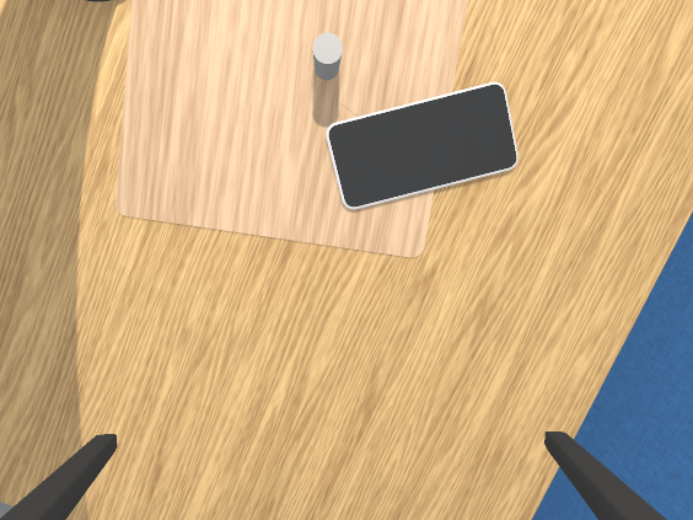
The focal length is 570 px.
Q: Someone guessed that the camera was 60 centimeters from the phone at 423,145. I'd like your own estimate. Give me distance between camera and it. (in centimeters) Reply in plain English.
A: In camera coordinates, the phone at 423,145 has a depth of 46 centimeters.
